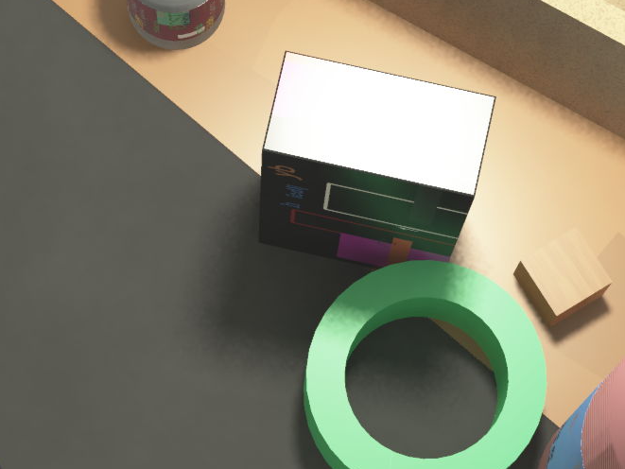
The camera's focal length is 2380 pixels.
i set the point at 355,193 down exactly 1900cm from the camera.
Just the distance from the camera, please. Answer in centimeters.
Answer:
1900cm can't be right. It looks like about 102.8cm.
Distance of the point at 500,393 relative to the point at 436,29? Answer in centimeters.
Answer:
~18.5cm.
